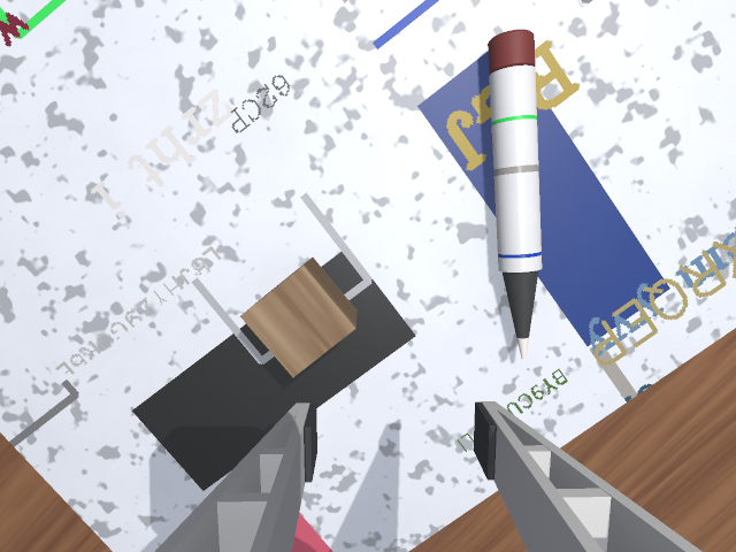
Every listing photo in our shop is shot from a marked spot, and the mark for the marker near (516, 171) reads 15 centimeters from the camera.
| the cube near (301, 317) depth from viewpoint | 14.4 centimeters. |
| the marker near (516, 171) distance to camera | 15 centimeters. |
